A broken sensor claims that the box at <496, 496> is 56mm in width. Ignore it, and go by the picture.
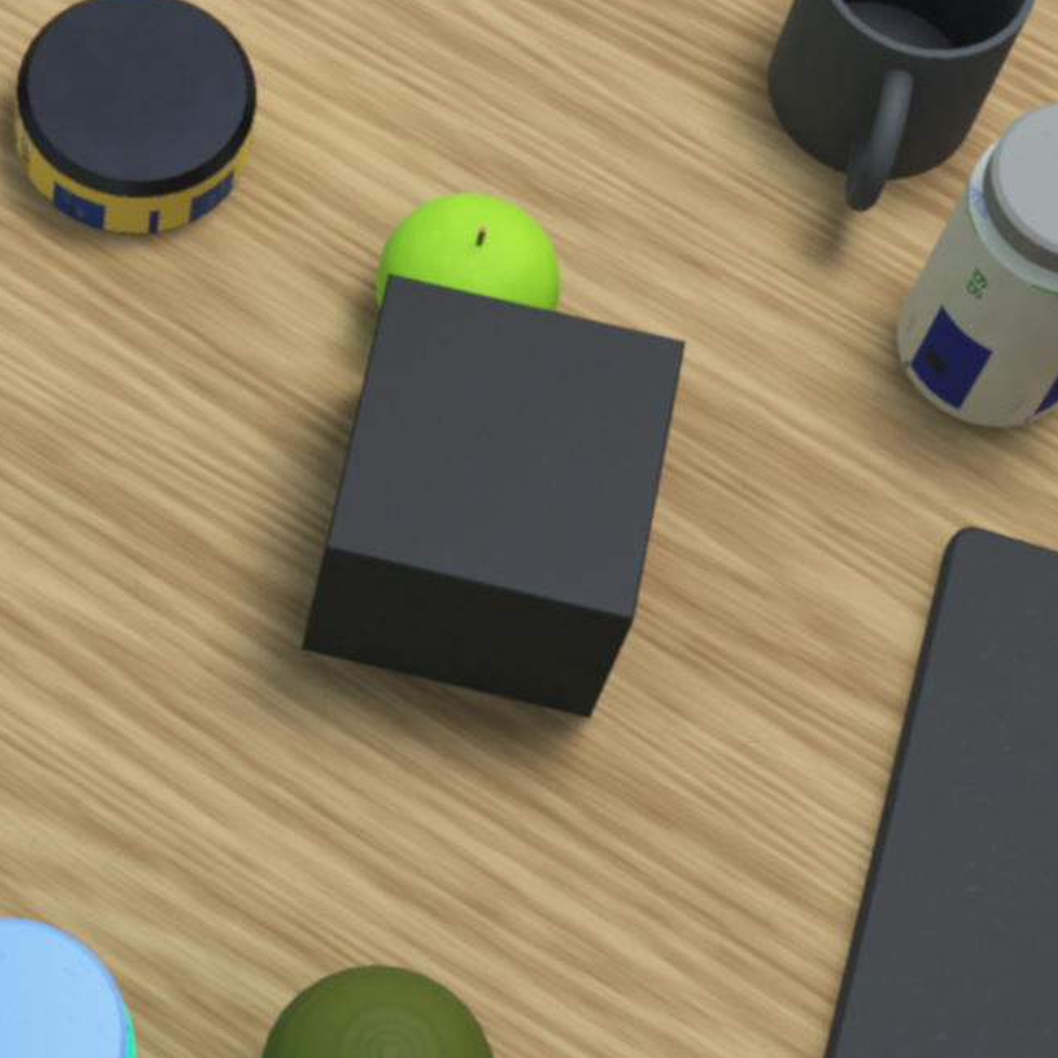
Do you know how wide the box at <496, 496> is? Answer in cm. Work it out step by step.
Depth ≈ 111.0 cm
Edge pixels: (346, 461), (650, 532)
Span in the image = √((650 - 346)² + (532 - 461)²) = 312 px
Focal length ≈ 3510 px
Physical span = depth · span in the image / focal length = 111.0 · 312 / 3510 = 9.9 cm
